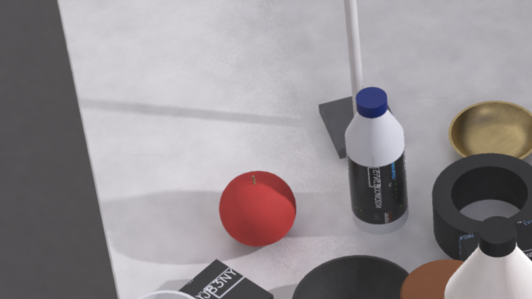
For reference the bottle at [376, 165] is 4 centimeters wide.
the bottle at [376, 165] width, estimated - 4 centimeters
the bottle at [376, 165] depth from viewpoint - 137 centimeters
